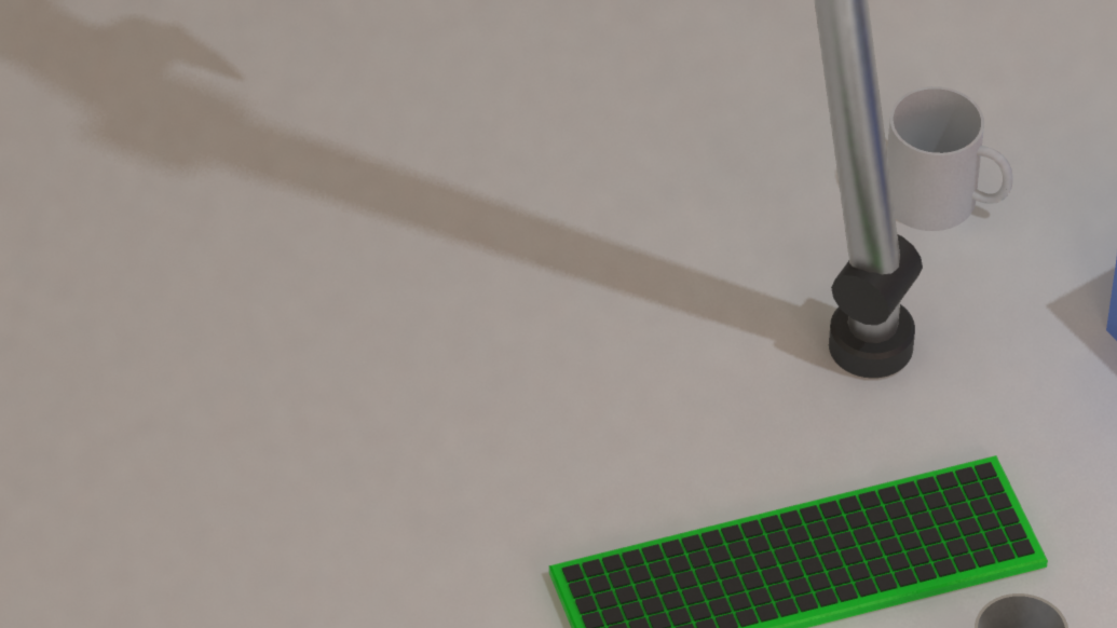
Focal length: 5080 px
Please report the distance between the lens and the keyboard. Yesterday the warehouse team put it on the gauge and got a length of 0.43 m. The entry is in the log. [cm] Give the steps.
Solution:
Real span = 43.0 cm (from the question)
Edge pixels: (570, 623), (1023, 510)
Apparent span = √((1023 − 570)² + (623 − 510)²) = 467 px
Depth = focal length × real span / apparent span = 5080 × 43.0 / 467 = 467.8 cm
